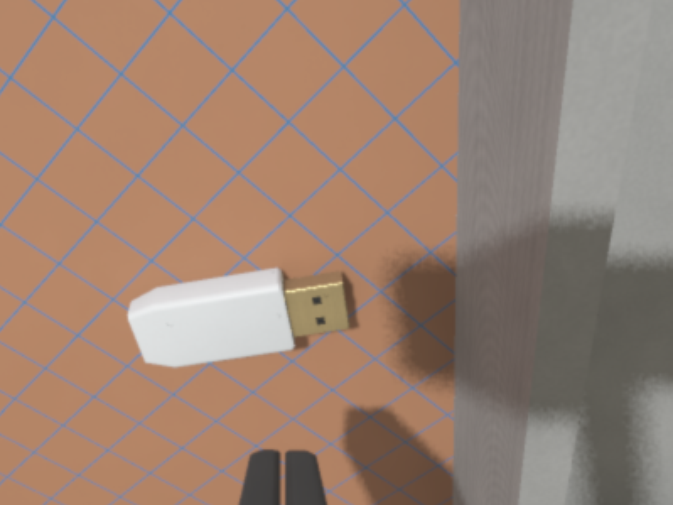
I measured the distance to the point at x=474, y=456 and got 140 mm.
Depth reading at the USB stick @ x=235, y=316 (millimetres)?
127 mm.
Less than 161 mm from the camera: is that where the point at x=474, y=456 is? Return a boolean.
True
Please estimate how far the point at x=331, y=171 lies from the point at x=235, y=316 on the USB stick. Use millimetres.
I get 34 mm.
